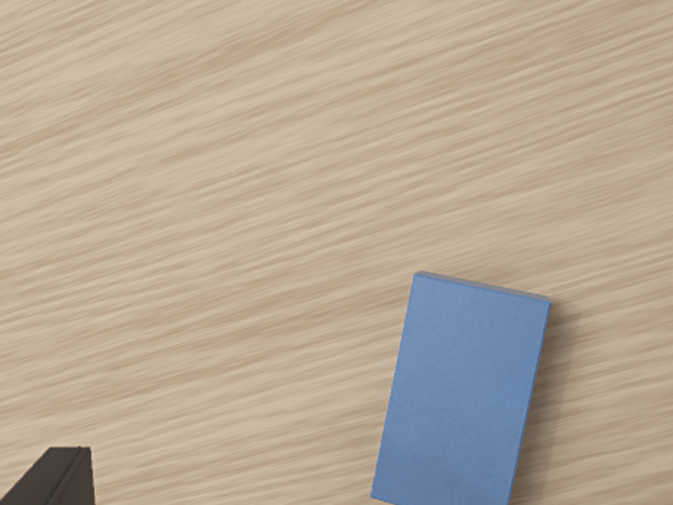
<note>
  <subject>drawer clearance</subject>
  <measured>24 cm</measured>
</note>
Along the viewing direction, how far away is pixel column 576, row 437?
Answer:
15.7 cm
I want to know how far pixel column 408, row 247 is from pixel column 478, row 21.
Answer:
4.9 cm
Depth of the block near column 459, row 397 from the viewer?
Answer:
14.8 cm
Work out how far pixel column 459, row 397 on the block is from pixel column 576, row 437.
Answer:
2.8 cm
